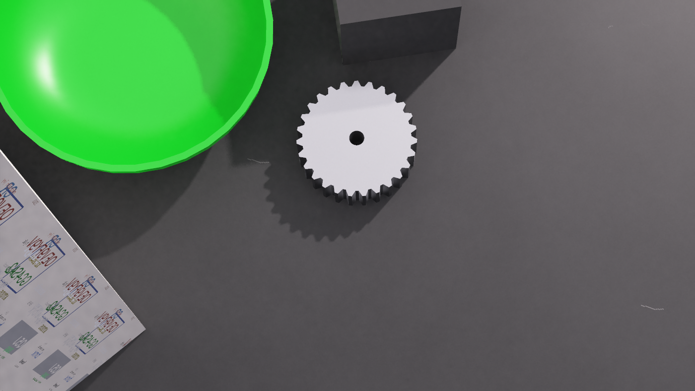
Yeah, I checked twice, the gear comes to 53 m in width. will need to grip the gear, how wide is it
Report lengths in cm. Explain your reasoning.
53 m can't be right, so I'll go by the picture.
Depth ≈ 70.6 cm
Edge pixels: (296, 143), (416, 143)
Size in pixels = 416 − 296 = 120 px
Focal length ≈ 1590 px
Actual size = depth × size in pixels ÷ focal length = 70.6 × 120 ÷ 1590 = 5.3 cm
